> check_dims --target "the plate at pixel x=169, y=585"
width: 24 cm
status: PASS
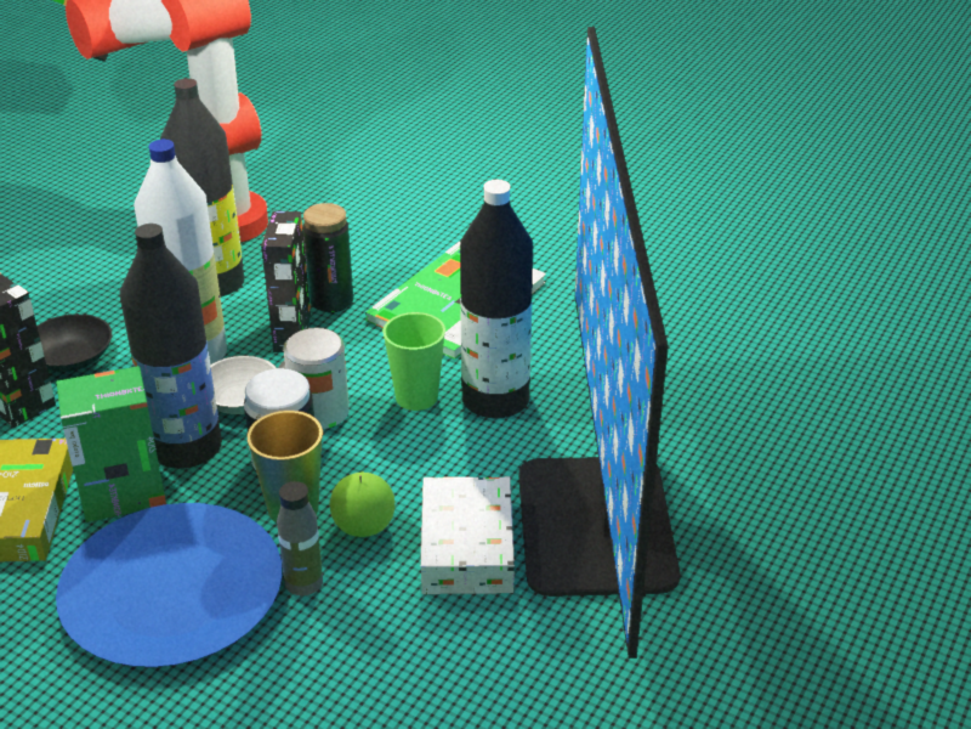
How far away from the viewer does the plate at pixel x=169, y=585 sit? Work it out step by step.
Real size = 24.0 cm (your figure)
Endpoints: (60, 620), (277, 548)
Size in pixels = √((277 - 60)² + (620 - 548)²) = 229 px
Focal length ≈ 1380 px
Depth = focal length · real size / size in pixels = 1380 · 24.0 / 229 = 144.6 cm
